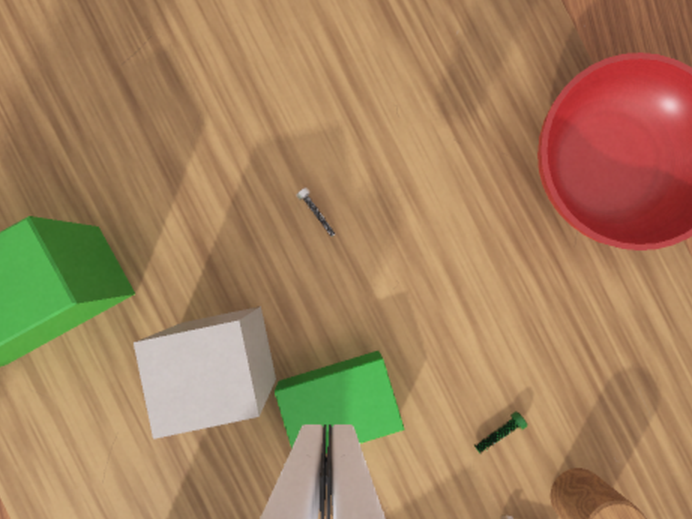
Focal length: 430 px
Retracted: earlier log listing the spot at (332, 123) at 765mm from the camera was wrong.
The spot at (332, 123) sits 240mm from the camera.
